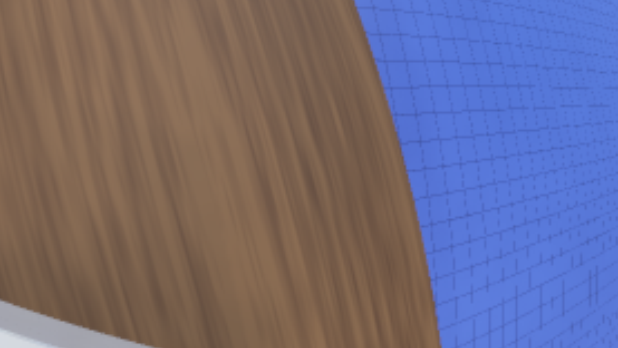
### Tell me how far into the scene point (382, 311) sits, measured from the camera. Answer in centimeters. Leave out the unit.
20.5

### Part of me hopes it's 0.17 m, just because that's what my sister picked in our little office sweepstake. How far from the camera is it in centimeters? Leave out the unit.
20.5

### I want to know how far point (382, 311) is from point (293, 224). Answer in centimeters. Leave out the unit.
6

